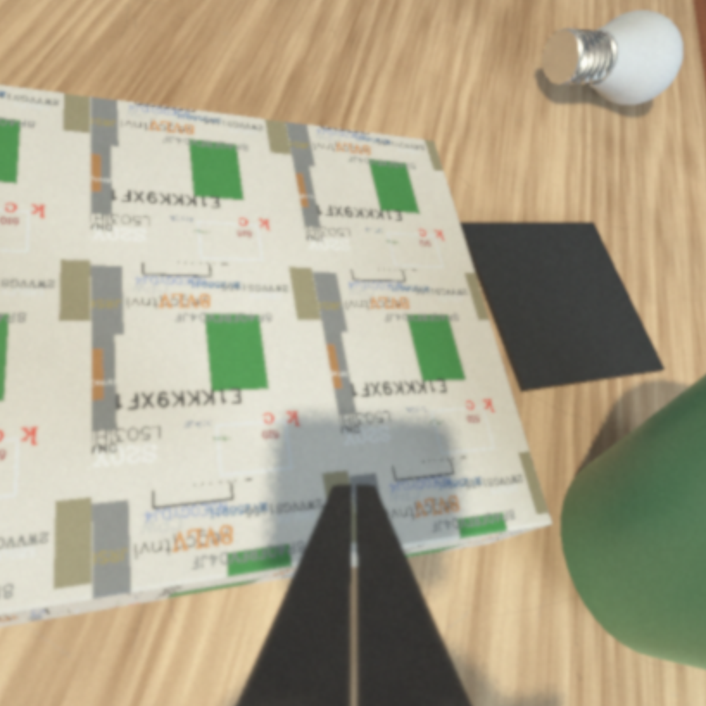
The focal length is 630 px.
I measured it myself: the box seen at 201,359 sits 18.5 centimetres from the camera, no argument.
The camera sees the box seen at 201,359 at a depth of 18.5 centimetres.
